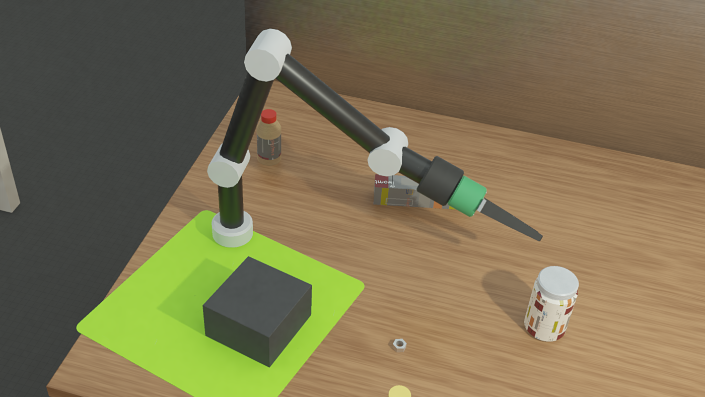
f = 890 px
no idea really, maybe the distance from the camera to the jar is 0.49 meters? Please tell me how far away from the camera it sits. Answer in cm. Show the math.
True size ≈ 12.6 cm
Edge pixels: (539, 339), (562, 267)
Size in pixels = √((562 - 539)² + (339 - 267)²) = 76 px
Depth = focal length · true size / size in pixels = 890 · 12.6 / 76 = 147.6 cm
